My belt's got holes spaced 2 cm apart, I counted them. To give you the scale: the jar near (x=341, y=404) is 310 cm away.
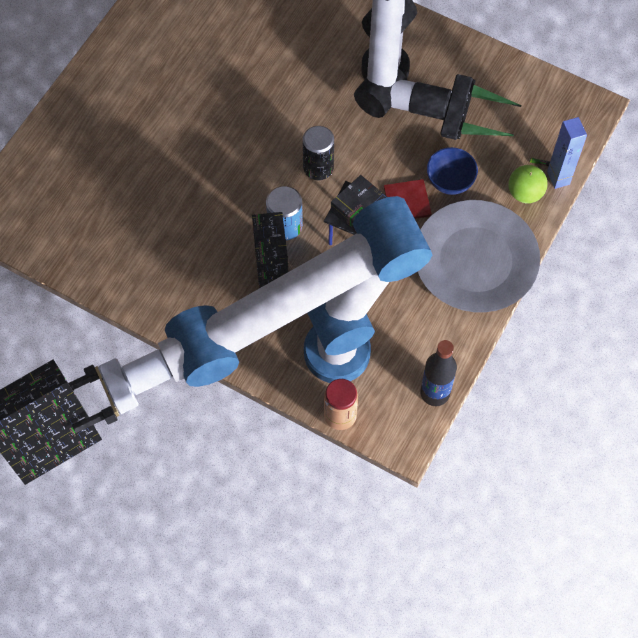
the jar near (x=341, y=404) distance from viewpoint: 310 cm
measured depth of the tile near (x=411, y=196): 350 cm
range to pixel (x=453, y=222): 346 cm
